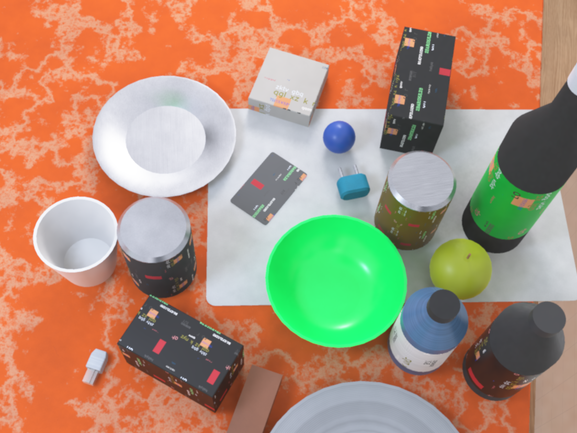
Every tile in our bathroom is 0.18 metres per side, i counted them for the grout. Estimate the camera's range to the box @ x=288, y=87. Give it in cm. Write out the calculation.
Physical size ≈ 8.2 cm
Opposite edges: (257, 77), (320, 96)
Apparent size = √((320 − 257)² + (96 − 77)²) = 66 px
Focal length ≈ 780 px
Depth = focal length × physical size ÷ apparent size = 780 × 8.2 ÷ 66 = 96.9 cm
